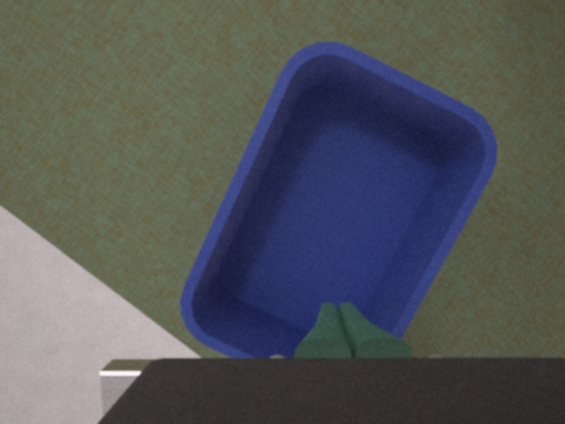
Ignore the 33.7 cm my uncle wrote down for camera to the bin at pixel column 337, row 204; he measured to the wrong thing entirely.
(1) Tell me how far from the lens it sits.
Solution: 25.2 cm
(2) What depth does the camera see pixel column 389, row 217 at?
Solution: 25 cm
